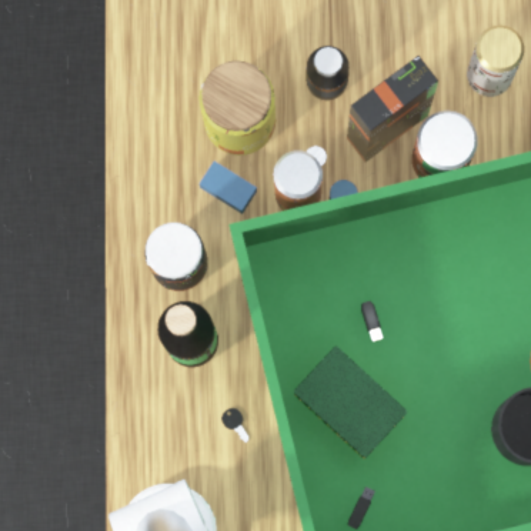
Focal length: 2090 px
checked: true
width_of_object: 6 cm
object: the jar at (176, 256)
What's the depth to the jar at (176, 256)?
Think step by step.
Real size ≈ 6.0 cm, as given
Opposite edges: (149, 266), (203, 247)
Size in the image = sqrt((203 - 149)^2 + (266 - 247)^2) = 57 px
Distance from the camera = focal length * real size / size in the image = 2090 * 6.0 / 57 = 220.0 cm
